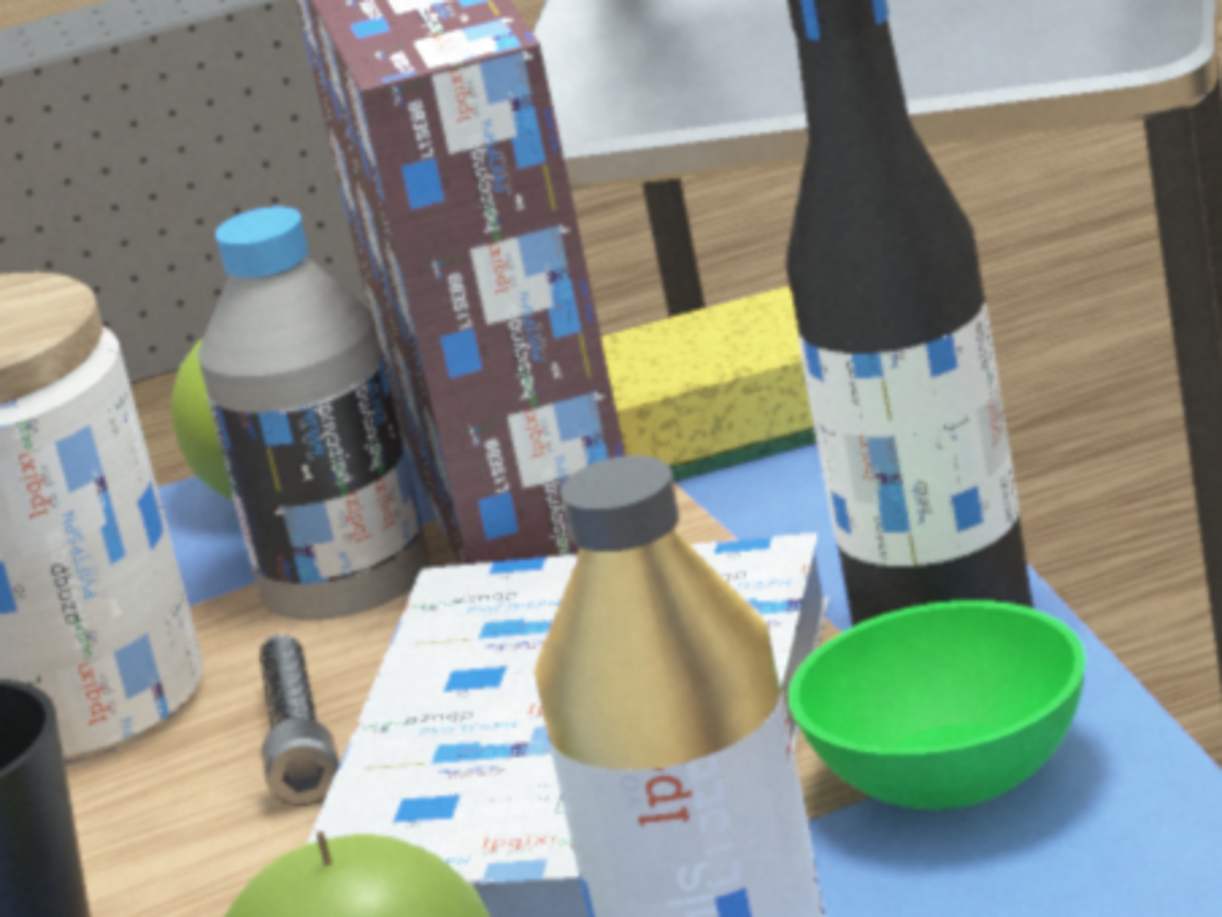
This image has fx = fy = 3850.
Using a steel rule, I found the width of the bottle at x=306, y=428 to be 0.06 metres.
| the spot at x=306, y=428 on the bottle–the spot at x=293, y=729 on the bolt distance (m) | 0.13 |
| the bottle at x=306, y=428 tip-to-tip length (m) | 0.14 |
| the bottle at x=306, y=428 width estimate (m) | 0.06 |
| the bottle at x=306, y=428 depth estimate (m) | 1.28 |
